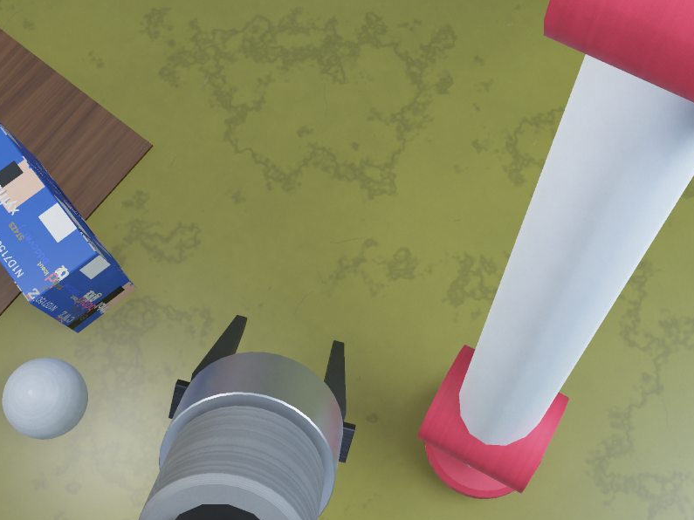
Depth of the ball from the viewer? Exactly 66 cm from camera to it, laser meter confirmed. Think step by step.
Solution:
Distance ≈ 66.0 cm (your figure)
There's nothing to calculate: the depth is 66.0 cm.
